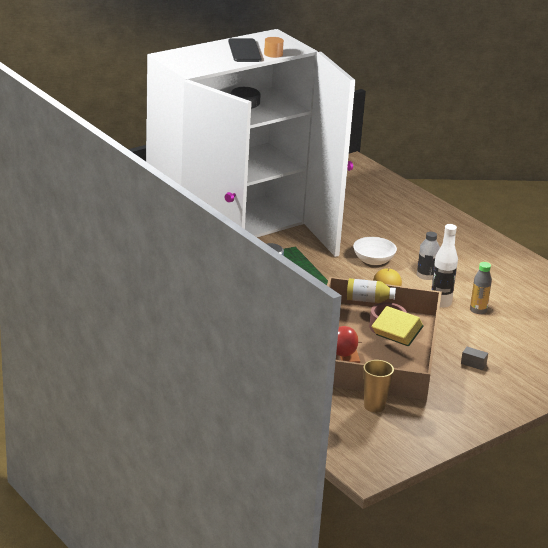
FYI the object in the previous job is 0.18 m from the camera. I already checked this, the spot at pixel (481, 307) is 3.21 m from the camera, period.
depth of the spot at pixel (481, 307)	3.21 m
